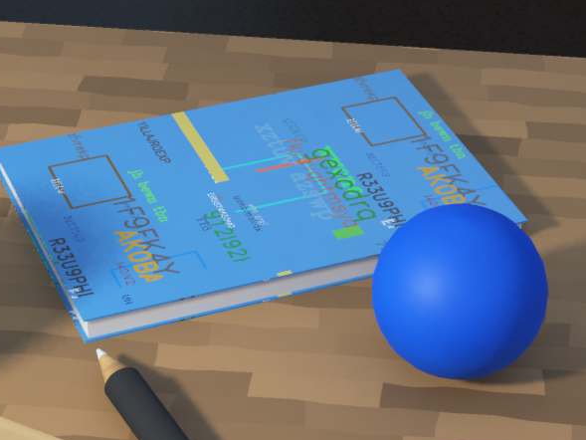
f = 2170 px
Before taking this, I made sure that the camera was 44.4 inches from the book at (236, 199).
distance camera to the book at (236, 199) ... 44.4 inches
